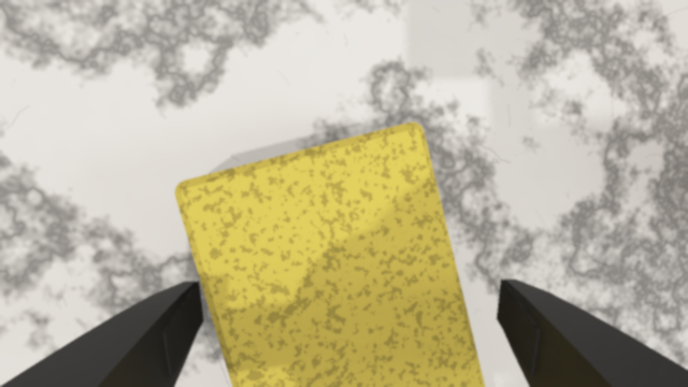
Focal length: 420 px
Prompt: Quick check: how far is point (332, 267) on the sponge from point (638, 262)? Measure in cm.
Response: 11.5 centimetres

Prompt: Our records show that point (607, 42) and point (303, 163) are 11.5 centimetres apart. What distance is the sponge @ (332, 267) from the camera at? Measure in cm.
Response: 10.4 centimetres

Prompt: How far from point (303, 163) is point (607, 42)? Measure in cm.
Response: 11.5 centimetres

